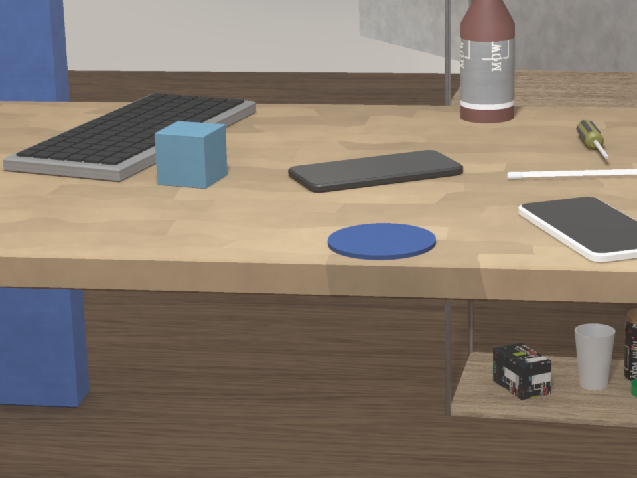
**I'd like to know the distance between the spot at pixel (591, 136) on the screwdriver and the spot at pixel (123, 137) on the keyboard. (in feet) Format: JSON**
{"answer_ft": 1.5}

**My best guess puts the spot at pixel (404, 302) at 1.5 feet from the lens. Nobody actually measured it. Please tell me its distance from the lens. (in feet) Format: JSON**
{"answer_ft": 13}

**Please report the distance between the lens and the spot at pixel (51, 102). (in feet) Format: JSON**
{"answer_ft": 6.5}

